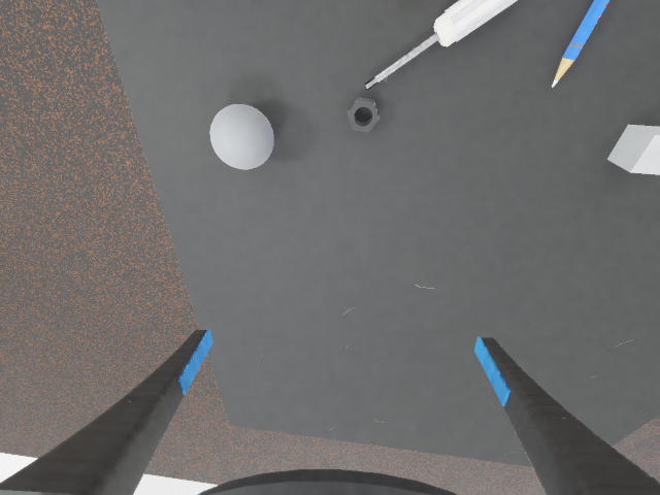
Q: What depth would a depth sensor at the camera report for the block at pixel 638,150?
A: Looks like 25.5 centimeters.
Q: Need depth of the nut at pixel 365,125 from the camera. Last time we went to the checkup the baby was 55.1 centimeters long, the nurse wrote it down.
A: 28 centimeters.
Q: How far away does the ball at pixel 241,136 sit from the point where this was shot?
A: Maybe 25.5 centimeters.
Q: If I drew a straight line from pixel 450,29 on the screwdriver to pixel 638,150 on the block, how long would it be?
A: Approximately 19.1 centimeters.
